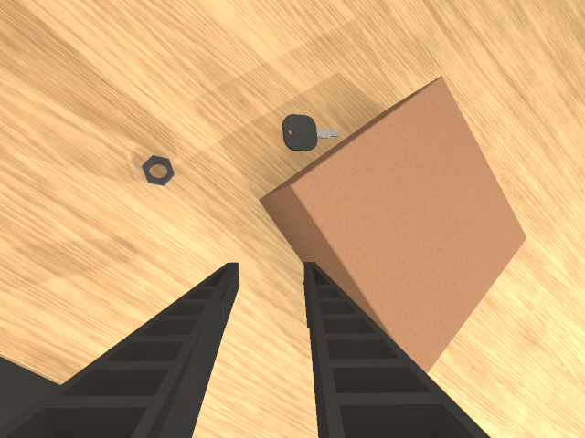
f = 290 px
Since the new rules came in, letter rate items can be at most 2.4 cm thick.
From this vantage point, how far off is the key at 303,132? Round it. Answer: ~23 cm.
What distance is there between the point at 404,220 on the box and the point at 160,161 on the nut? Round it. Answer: ~16 cm.
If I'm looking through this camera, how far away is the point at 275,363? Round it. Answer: ~21 cm.
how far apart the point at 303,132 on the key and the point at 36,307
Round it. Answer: ~20 cm.
